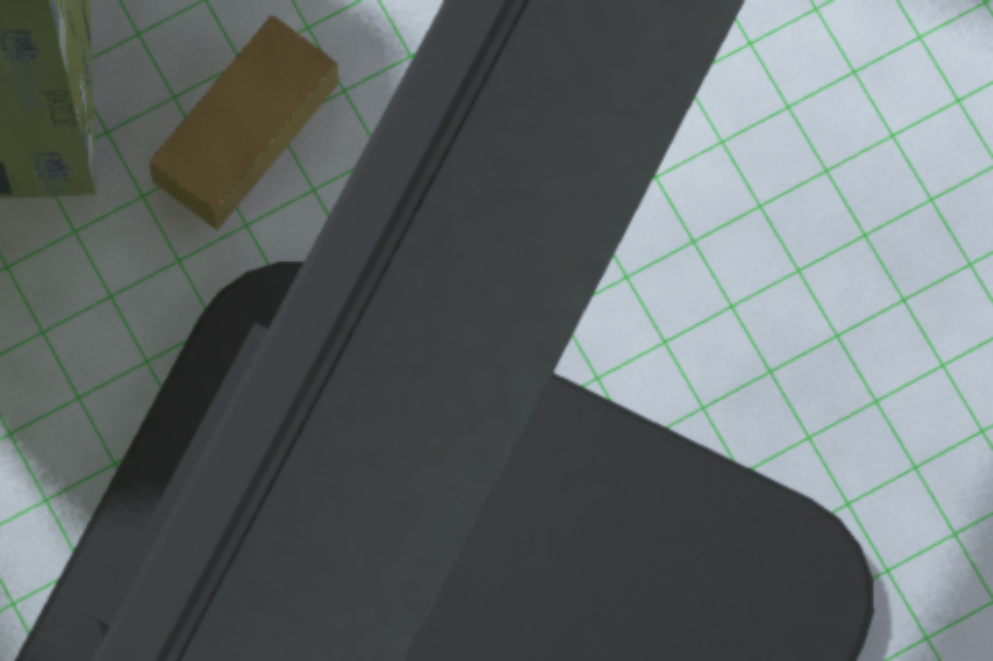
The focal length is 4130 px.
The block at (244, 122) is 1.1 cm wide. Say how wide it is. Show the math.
Physical size = 1.1 cm, as given
No estimate is needed, so the answer is 1.1 cm.
